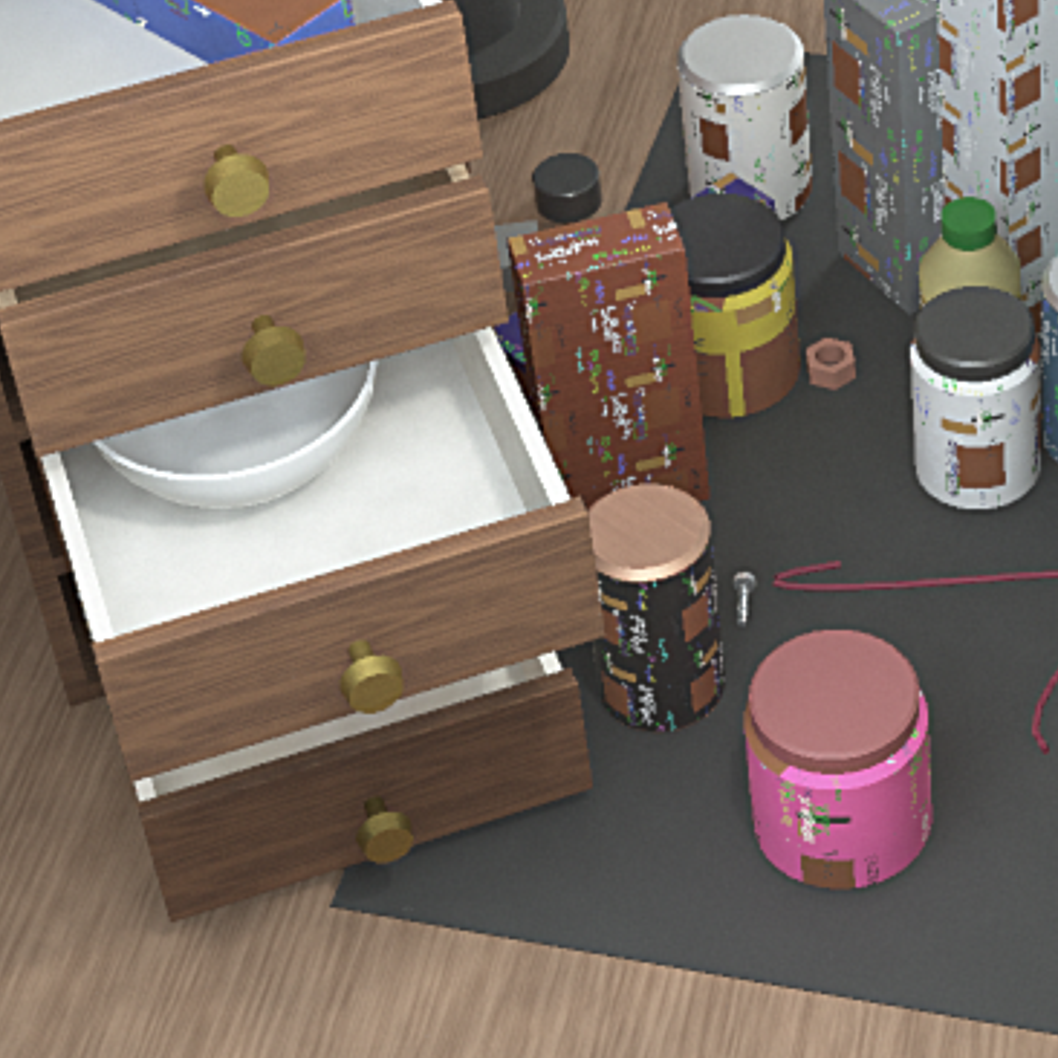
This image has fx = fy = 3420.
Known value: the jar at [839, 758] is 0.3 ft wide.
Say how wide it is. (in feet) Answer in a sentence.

The physical width of the jar at [839, 758] comes out to 0.3 ft.

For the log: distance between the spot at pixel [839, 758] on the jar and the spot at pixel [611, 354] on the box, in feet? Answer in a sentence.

The spot at pixel [839, 758] on the jar and the spot at pixel [611, 354] on the box are 1 ft apart.

